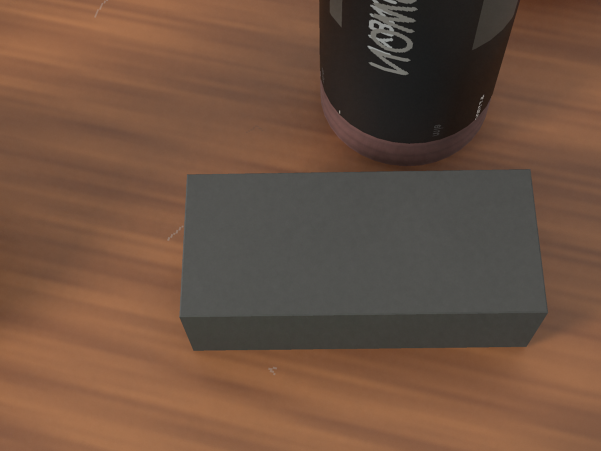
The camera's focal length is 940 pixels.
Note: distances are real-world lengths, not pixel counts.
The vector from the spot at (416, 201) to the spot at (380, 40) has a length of 5 centimeters.
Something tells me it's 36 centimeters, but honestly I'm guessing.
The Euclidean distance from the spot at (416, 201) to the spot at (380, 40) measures 5 centimeters.
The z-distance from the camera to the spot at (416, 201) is 27 centimeters.
